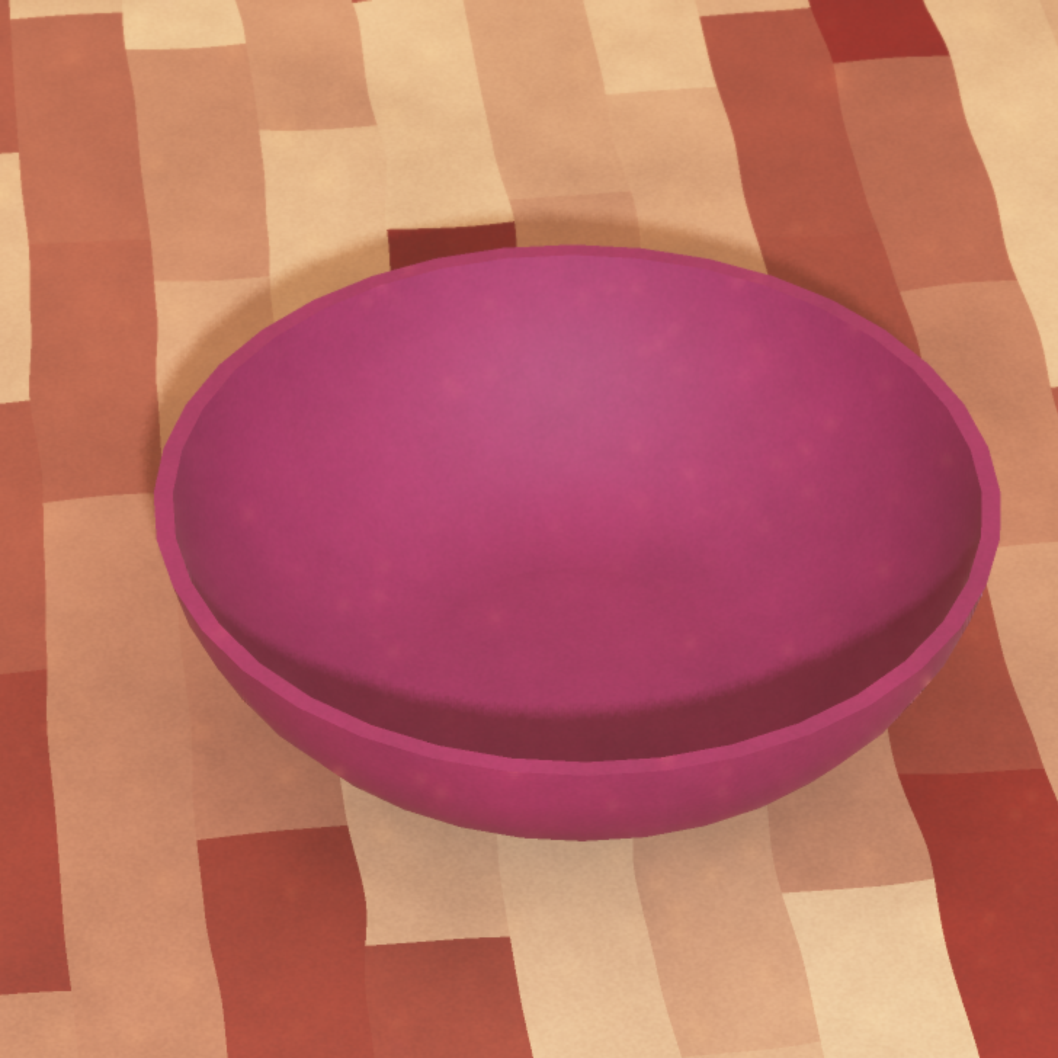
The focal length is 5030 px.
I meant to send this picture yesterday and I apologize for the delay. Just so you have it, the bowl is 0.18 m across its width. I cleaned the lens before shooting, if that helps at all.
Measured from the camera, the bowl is 1.16 m away.
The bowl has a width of 0.18 m.
